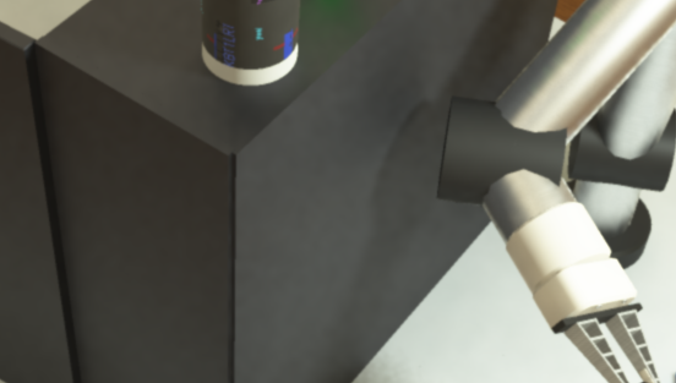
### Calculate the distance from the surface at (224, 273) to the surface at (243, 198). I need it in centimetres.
7.9

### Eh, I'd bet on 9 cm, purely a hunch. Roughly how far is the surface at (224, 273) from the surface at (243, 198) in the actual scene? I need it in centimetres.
7.9

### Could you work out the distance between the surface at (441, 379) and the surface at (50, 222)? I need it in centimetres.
48

